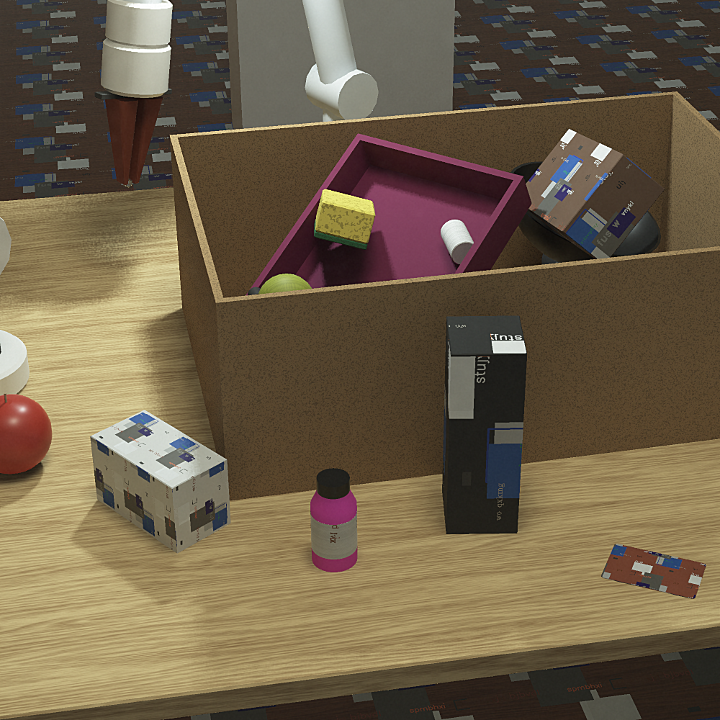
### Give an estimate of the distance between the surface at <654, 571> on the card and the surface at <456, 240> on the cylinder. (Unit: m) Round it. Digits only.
0.4

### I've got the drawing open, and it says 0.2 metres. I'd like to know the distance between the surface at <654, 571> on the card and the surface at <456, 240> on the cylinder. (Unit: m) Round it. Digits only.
0.2

